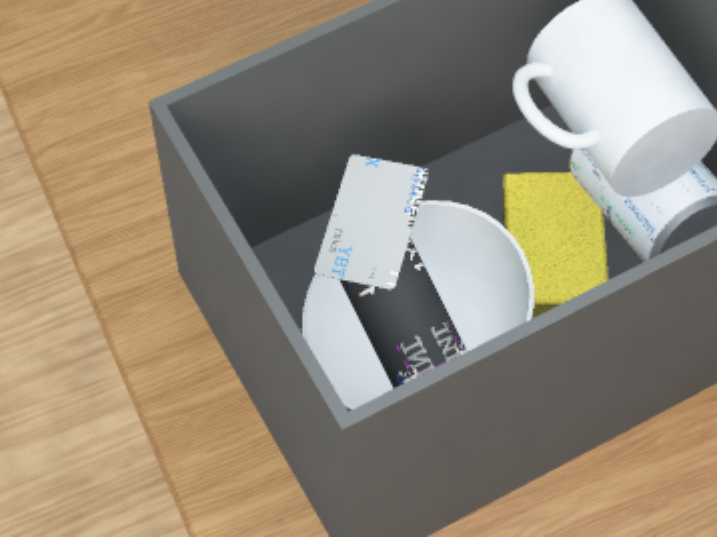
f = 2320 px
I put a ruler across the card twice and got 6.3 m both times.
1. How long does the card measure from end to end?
0.08 m
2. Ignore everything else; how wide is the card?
It looks closer to 0.05 m, so I'd double-check that 6.3 m.
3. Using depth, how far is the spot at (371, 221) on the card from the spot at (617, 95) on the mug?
0.18 m
